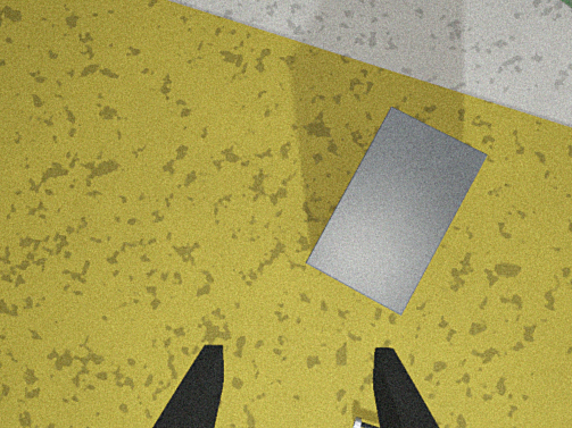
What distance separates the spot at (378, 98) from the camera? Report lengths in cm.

Approximately 36.4 centimeters.

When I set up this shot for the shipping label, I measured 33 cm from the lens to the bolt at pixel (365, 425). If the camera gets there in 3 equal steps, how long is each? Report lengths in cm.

It works out to 11 centimeters.

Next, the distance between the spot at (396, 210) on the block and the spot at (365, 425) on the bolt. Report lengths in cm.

14.3 centimeters

